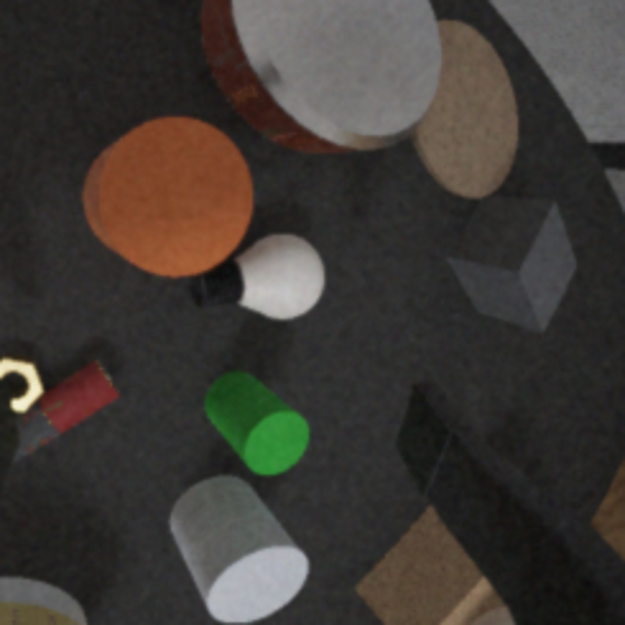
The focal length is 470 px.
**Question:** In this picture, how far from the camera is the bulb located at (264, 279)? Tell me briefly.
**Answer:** Depth: 145 mm.

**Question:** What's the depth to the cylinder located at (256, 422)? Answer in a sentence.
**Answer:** It's roughly 143 mm from the lens.

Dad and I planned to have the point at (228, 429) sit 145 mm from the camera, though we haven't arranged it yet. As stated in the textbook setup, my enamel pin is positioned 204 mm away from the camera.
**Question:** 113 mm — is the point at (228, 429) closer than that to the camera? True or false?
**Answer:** false

